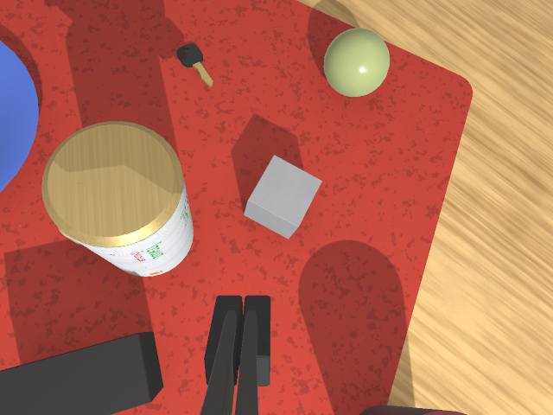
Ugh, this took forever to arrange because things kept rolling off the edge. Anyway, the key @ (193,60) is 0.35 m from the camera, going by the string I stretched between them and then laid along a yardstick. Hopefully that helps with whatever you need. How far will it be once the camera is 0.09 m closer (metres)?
Going by the figure you gave, it's 0.26 m.

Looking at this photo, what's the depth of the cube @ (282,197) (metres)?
0.286 m from the camera.

